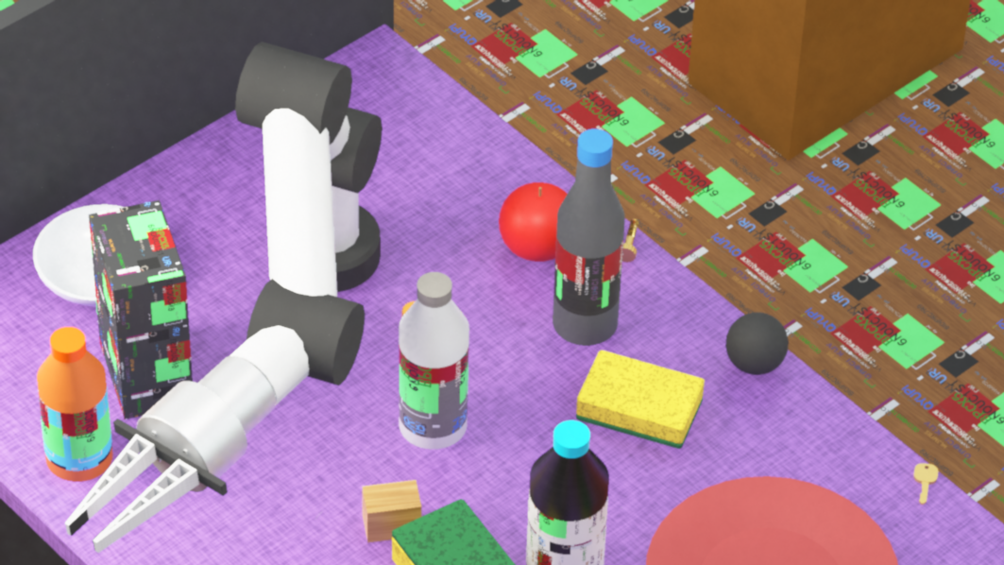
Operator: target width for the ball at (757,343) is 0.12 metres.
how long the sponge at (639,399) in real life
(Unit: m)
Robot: 0.1 metres.
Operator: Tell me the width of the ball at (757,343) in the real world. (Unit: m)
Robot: 0.05 metres.
